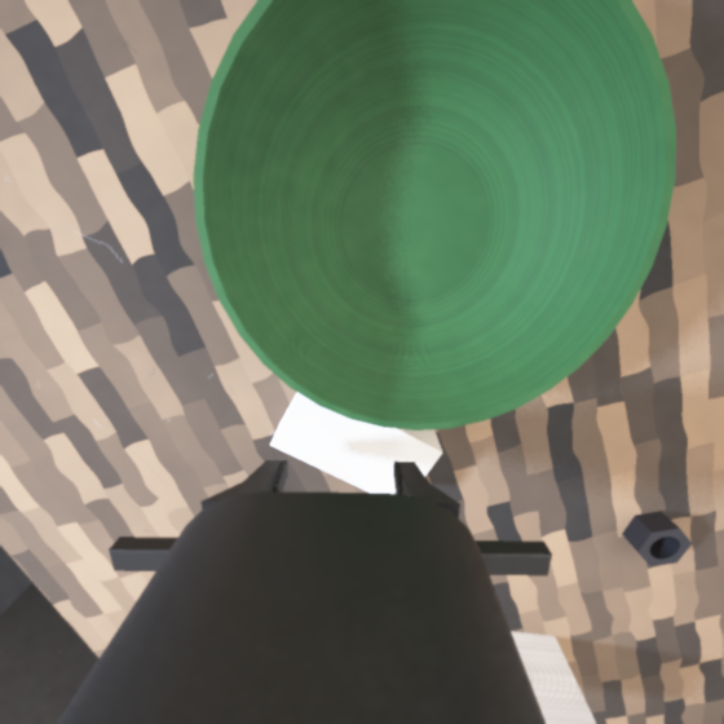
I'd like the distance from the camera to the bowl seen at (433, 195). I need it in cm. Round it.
15

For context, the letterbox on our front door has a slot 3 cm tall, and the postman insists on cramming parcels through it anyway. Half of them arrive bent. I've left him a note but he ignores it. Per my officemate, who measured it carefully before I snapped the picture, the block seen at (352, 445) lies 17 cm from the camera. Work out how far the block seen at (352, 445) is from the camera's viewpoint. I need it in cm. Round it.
17

